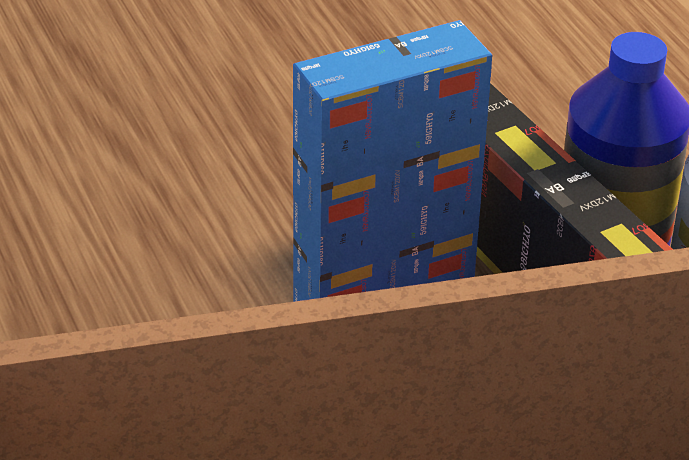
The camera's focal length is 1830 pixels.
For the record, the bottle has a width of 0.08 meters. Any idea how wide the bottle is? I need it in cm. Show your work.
True size = 8.0 cm (given)
No estimate is needed, so the answer is 8.0 cm.
